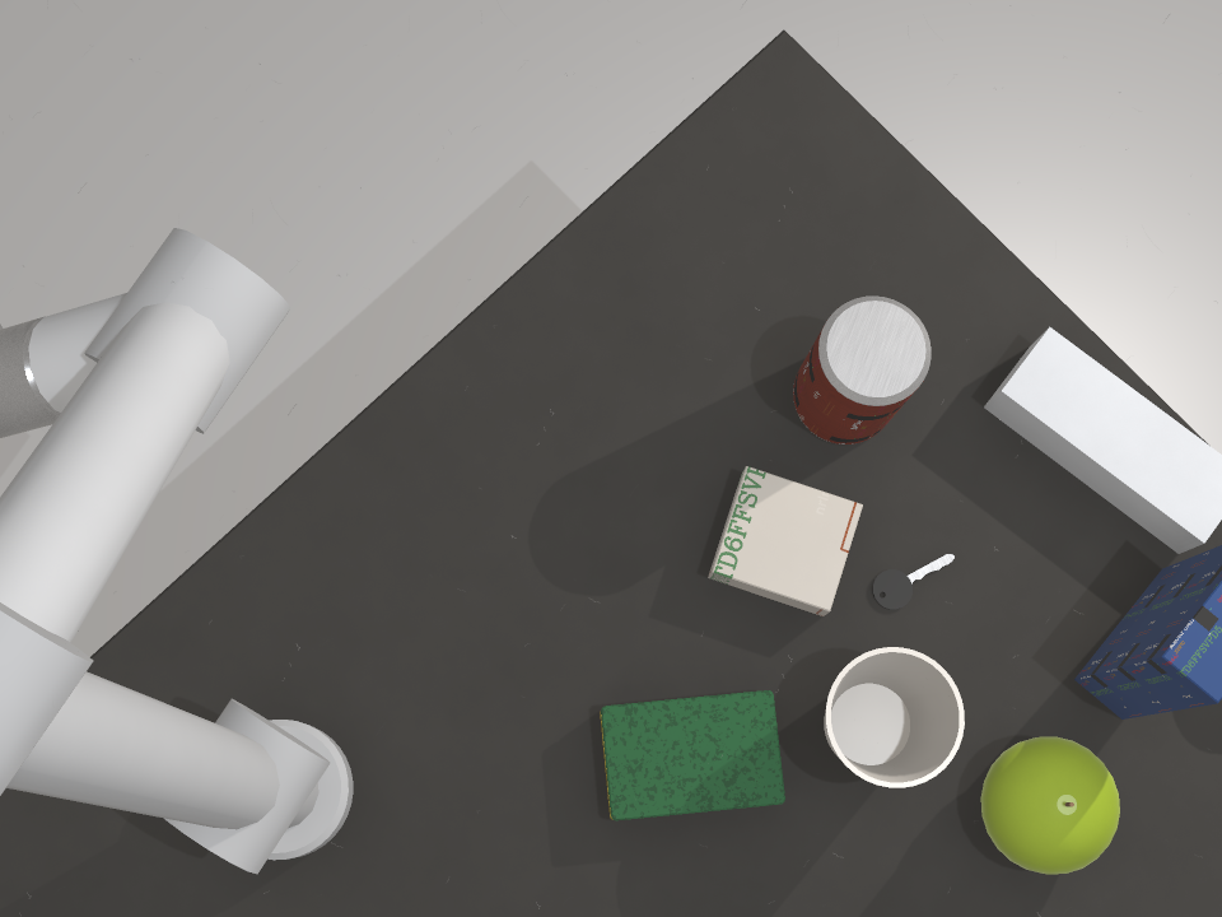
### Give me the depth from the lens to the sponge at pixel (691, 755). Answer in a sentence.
In camera coordinates, the sponge at pixel (691, 755) has a depth of 1.118 m.

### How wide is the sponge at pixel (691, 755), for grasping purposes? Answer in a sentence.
The physical width of the sponge at pixel (691, 755) comes out to 0.069 m.

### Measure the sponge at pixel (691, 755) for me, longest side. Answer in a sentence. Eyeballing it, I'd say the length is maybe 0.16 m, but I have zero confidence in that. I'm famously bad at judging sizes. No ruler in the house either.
The span of the sponge at pixel (691, 755) along its longest direction is 0.106 m.

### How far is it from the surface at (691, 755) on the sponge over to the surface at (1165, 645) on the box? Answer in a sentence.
Measured point to point, the surface at (691, 755) on the sponge and the surface at (1165, 645) on the box are 0.288 m apart.

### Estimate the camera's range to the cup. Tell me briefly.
The camera is separated from the cup by 1.148 m.

